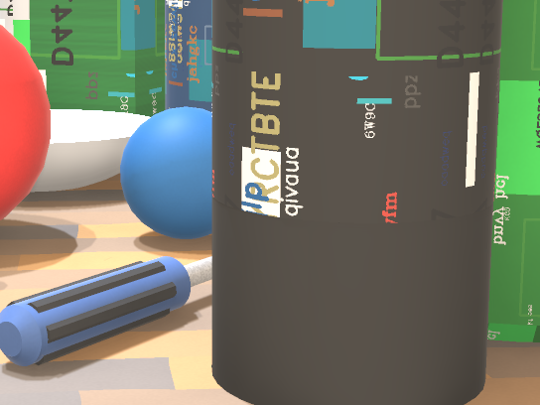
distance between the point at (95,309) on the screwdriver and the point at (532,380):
9.9 centimeters
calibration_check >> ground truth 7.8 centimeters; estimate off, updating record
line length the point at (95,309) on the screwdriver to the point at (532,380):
7.8 centimeters
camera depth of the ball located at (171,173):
29.1 centimeters
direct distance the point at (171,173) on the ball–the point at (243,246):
10.2 centimeters
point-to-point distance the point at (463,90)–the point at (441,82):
0.5 centimeters
